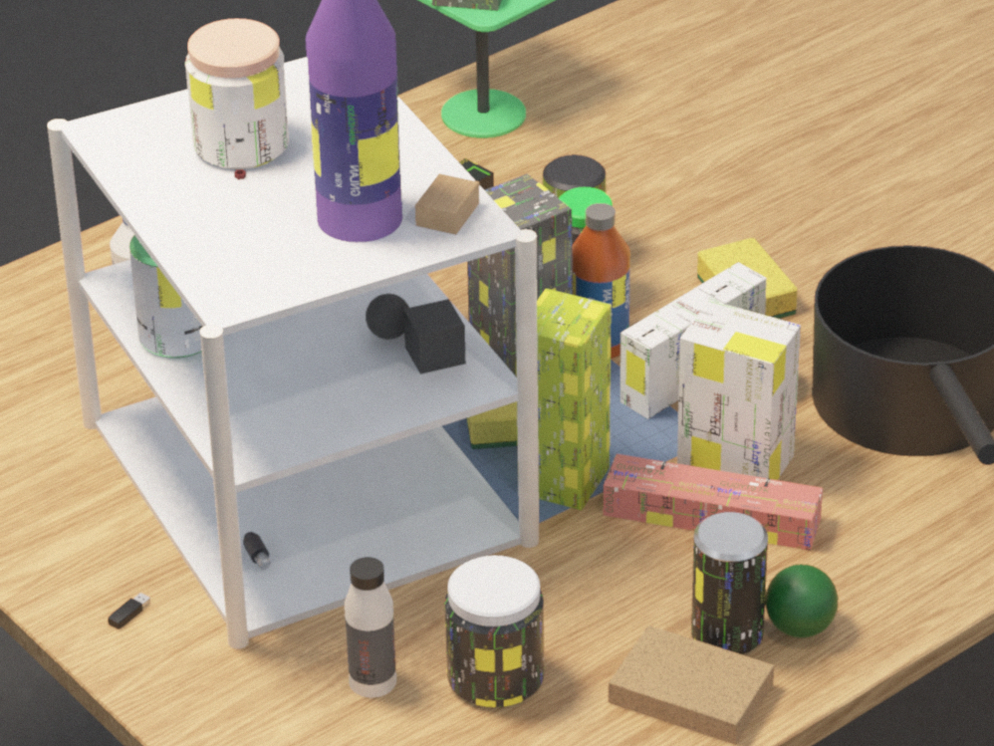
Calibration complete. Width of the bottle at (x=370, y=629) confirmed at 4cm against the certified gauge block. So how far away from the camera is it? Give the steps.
Real span ≈ 4.0 cm (given)
Edge pixels: (345, 628), (393, 625)
Span in pixels = √((393 - 345)² + (628 - 625)²) = 48 px
Focal length ≈ 3120 px
Distance from the camera = focal length · real span / span in pixels = 3120 · 4.0 / 48 = 260.0 cm
